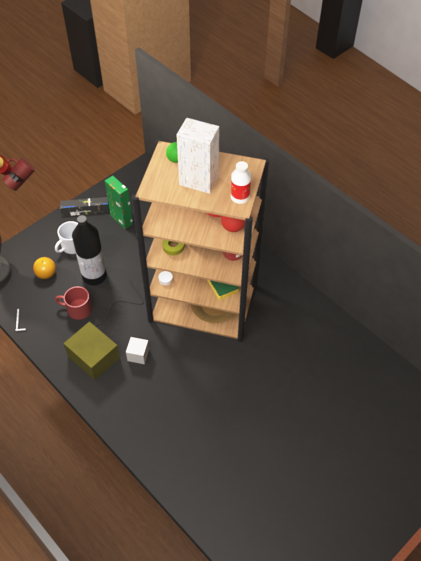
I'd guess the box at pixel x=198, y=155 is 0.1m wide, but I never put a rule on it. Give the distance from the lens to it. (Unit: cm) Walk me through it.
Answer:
Physical size ≈ 10.7 cm
Endpoints: (178, 155), (218, 155)
Apparent size = 218 − 178 = 40 px
Focal length ≈ 700 px
Distance from the camera = focal length × physical size / apparent size = 700 × 10.7 / 40 = 187.2 cm
